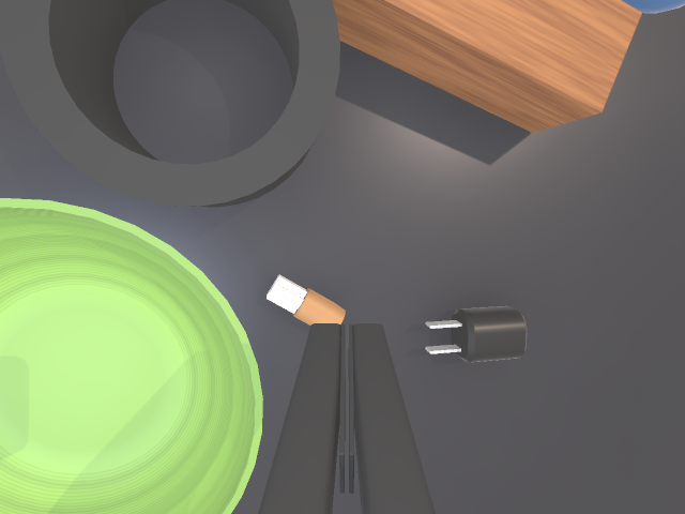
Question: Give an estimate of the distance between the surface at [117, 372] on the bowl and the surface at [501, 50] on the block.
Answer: My estimate is 208 mm.

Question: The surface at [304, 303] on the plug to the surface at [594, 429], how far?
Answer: They're about 190 mm apart.

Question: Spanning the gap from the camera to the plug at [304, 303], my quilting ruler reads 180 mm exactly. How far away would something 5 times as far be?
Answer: That would be 900 mm.

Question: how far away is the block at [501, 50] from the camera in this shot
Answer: Depth: 147 mm.

